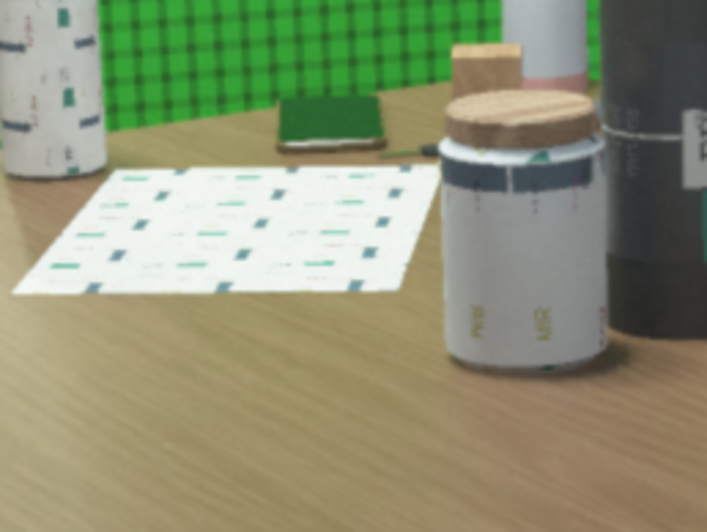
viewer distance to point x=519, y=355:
145 centimeters
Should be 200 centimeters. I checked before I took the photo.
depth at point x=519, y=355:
200 centimeters
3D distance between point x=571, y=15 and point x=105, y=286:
77 centimeters
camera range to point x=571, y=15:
288 centimeters
